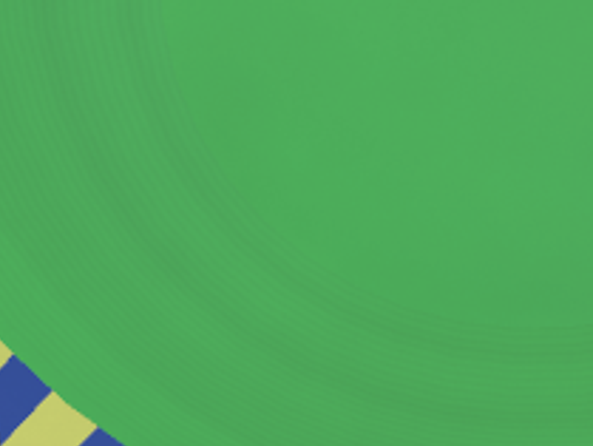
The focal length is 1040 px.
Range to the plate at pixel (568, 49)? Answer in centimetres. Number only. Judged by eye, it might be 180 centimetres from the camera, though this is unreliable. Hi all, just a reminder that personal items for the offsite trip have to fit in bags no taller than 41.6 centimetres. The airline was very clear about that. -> 15.8
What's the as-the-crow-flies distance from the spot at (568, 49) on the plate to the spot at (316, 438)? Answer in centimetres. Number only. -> 8.6
